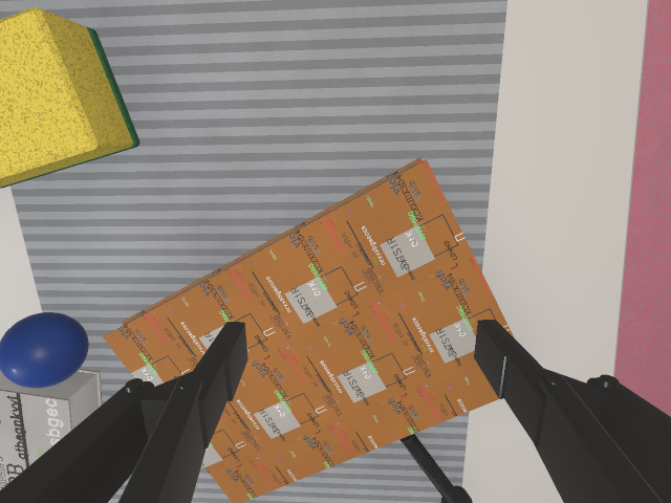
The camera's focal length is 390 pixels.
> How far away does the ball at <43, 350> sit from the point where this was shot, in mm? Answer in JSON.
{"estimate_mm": 211}
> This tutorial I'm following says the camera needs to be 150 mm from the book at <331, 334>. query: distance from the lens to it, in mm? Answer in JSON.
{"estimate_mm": 216}
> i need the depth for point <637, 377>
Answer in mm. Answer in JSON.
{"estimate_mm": 1053}
